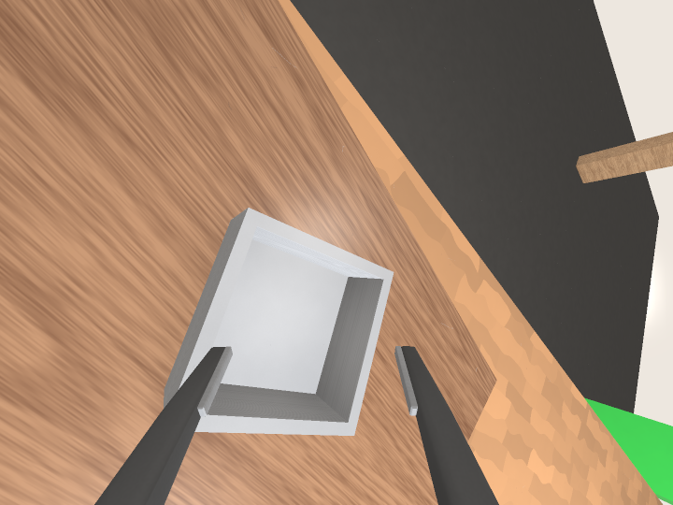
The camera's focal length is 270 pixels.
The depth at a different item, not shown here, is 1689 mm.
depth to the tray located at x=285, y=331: 197 mm.
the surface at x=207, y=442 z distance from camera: 170 mm.
